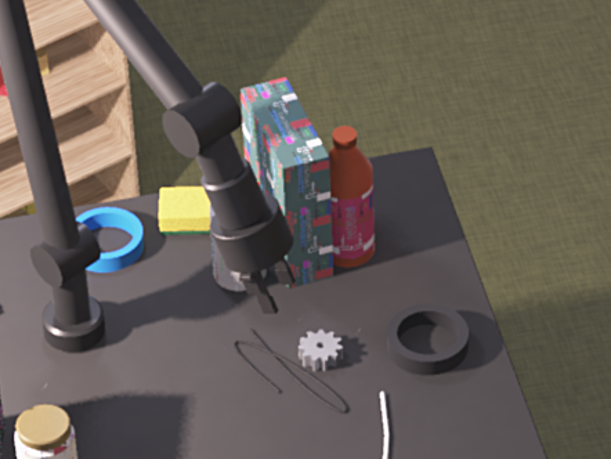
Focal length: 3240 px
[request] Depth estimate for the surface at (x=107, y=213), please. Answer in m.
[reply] 4.16 metres
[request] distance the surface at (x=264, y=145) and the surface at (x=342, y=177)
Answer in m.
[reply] 0.1 metres
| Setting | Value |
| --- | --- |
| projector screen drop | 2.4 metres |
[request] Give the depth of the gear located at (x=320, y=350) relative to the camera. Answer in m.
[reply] 3.97 metres
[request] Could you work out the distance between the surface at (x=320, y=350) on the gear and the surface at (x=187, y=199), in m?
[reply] 0.31 metres
